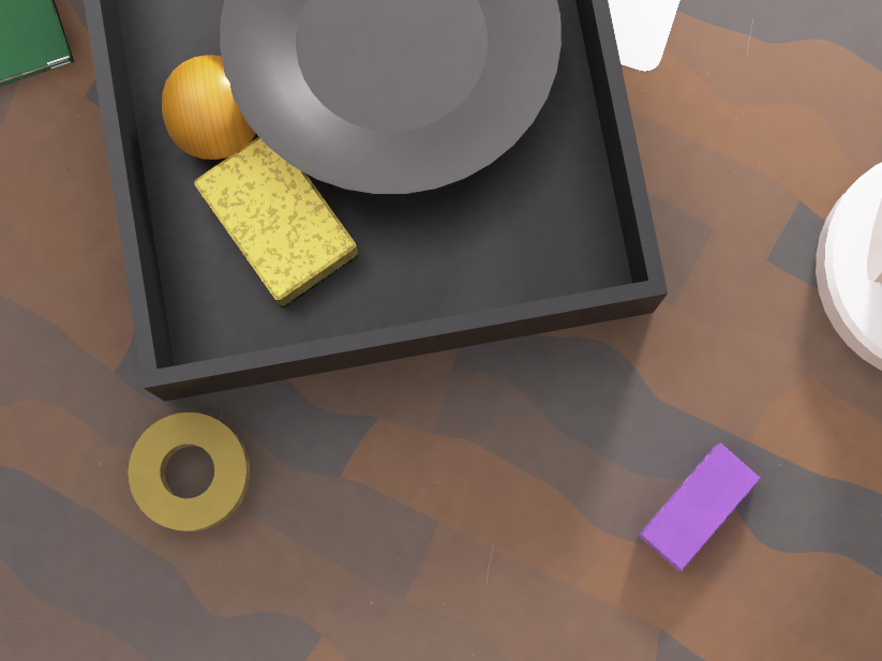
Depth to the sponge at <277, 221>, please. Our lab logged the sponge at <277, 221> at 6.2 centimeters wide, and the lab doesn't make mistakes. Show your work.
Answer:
Actual size ≈ 6.2 cm (as stated)
Opposite edges: (237, 246), (316, 190)
Size in pixels = √((316 − 237)² + (246 − 190)²) = 97 px
Focal length ≈ 1770 px
Distance = focal length × actual size / size in pixels = 1770 × 6.2 / 97 = 113.1 cm
